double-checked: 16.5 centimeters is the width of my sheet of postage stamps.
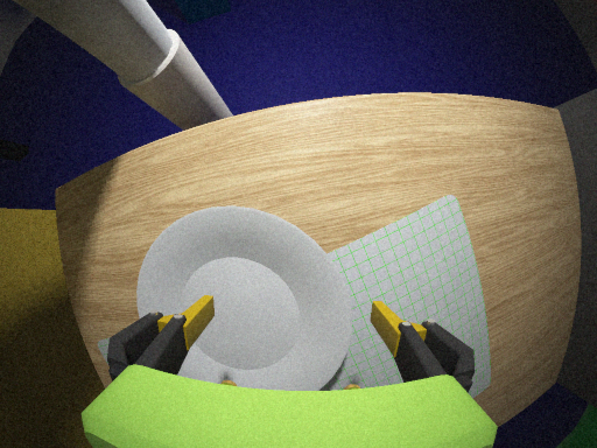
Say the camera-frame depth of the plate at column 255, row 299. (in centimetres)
20.5
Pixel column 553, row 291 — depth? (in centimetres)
20.1
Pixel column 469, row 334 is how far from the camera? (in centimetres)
20.5
